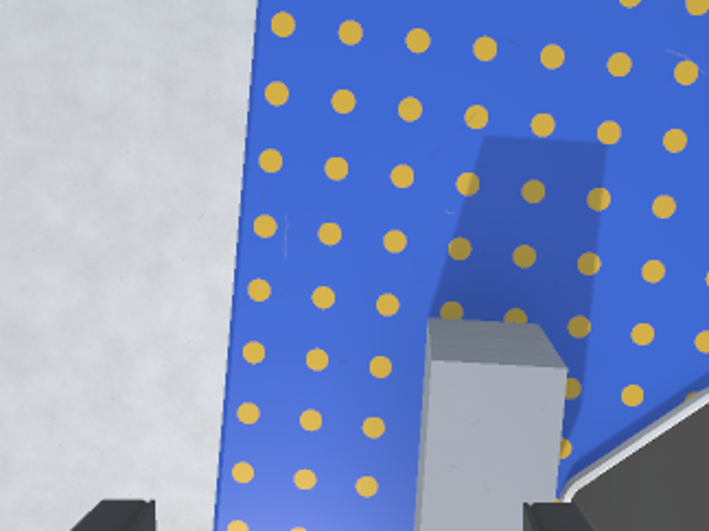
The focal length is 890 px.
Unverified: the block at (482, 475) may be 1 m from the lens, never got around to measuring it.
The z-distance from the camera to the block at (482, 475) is 0.248 m.
